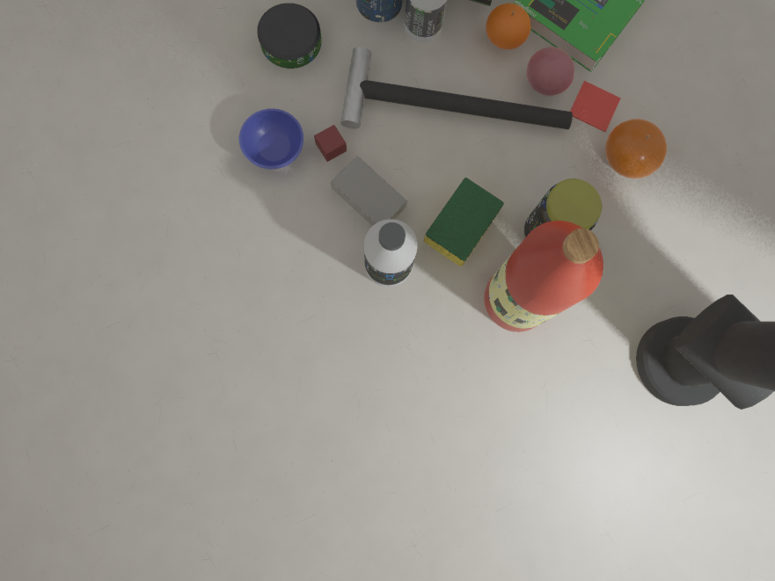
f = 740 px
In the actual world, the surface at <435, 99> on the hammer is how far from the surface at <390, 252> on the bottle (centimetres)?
27.1 cm

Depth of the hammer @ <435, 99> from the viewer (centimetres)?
101.1 cm

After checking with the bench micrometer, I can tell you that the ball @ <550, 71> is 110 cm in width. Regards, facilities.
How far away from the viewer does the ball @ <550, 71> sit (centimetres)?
99.5 cm

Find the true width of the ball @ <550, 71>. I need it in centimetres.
I think there's been a mix-up: it looks like 6.4 cm, not 110 cm.

